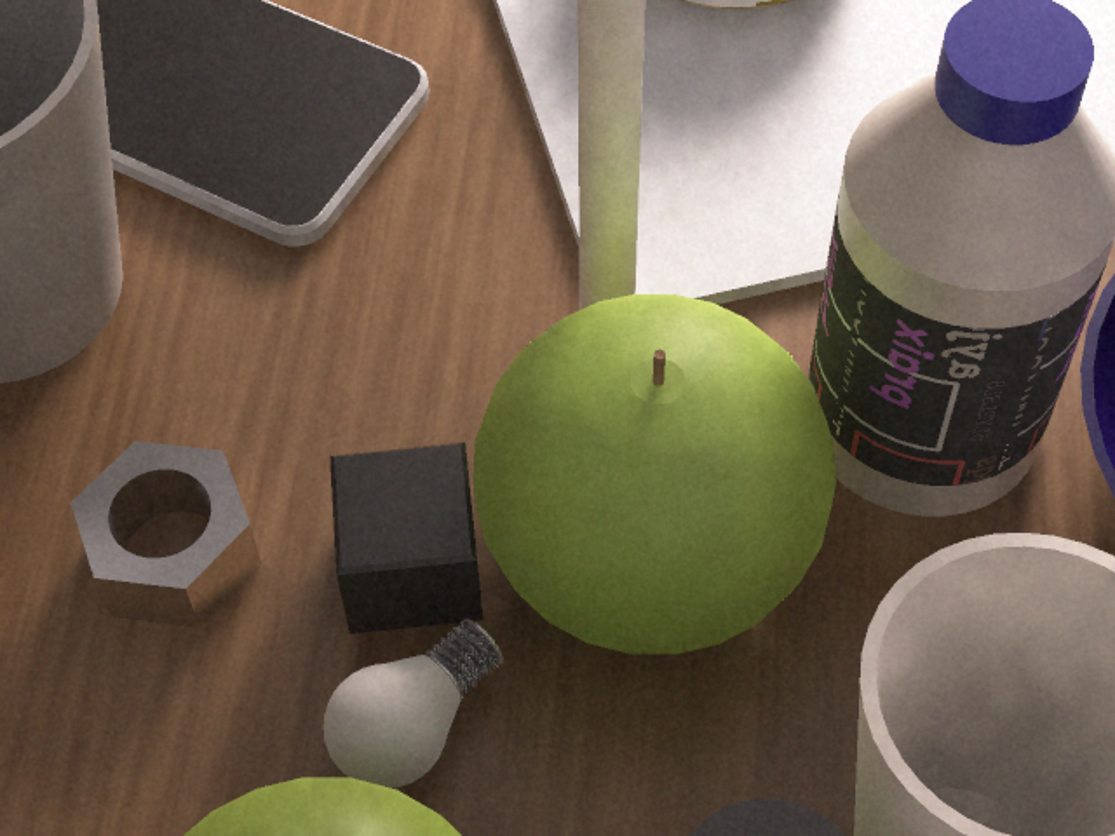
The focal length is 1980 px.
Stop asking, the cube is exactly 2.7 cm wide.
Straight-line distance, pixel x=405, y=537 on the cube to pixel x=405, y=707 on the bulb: 3.5 cm.
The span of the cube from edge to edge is 2.7 cm.
